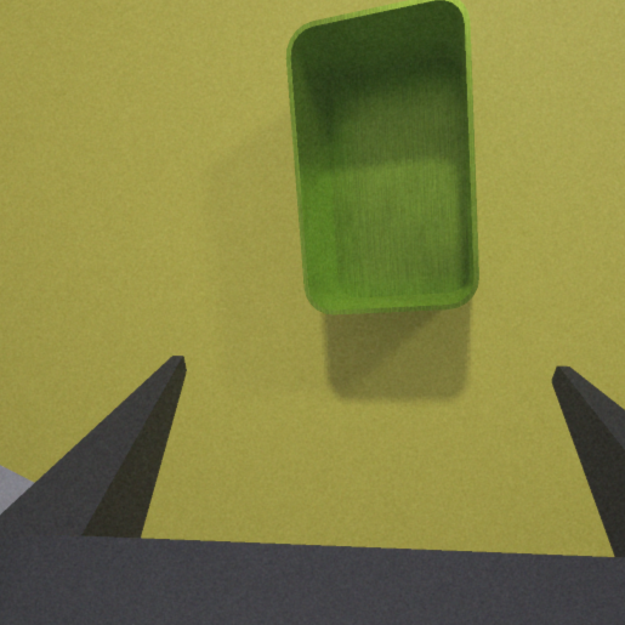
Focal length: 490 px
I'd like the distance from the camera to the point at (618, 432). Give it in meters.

0.102

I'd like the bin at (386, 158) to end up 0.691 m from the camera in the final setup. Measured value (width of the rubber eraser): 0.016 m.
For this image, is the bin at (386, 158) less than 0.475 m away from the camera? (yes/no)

Yes

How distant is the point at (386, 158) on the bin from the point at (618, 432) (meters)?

0.27

